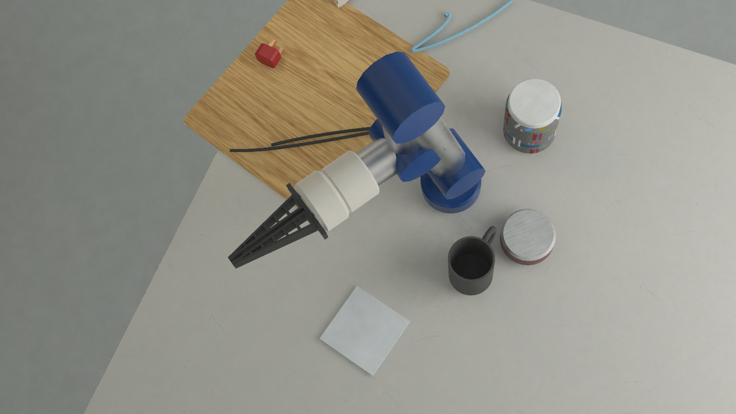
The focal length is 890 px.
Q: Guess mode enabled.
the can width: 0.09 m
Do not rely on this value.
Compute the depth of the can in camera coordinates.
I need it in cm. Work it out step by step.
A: Physical size ~ 8.3 cm
Edges: (501, 228), (553, 245)
Size in pixels = sqrt((553 - 501)**2 + (245 - 228)**2) = 55 px
Distance from the camera = focal length * physical size / size in pixels = 890 * 8.3 / 55 = 134.3 cm
